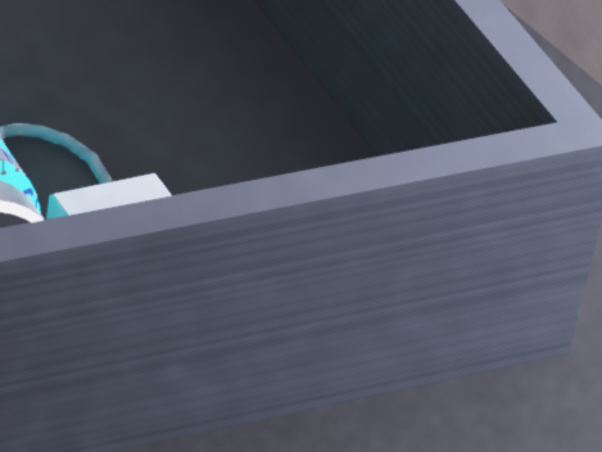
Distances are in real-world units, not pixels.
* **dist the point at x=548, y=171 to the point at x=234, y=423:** 109mm.
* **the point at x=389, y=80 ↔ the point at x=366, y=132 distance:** 25mm.
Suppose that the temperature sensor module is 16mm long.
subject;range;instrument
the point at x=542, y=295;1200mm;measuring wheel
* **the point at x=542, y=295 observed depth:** 1200mm.
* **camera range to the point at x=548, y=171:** 1170mm.
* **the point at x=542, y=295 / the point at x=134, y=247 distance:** 139mm.
